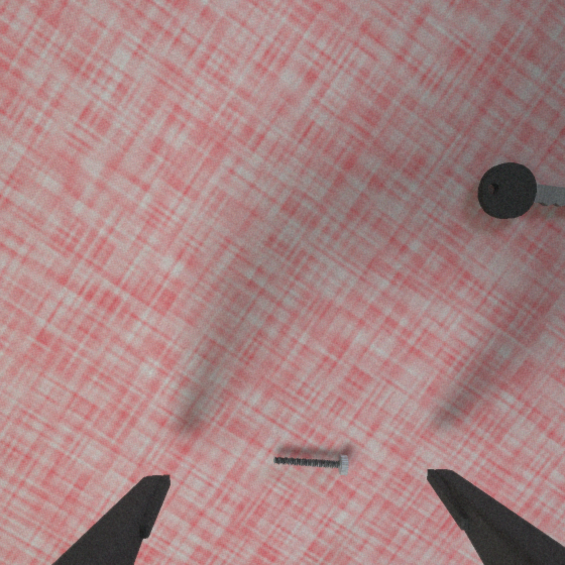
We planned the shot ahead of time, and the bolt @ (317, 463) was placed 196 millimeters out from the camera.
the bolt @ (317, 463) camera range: 196 millimeters
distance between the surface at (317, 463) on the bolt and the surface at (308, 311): 69 millimeters
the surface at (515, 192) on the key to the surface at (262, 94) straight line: 117 millimeters
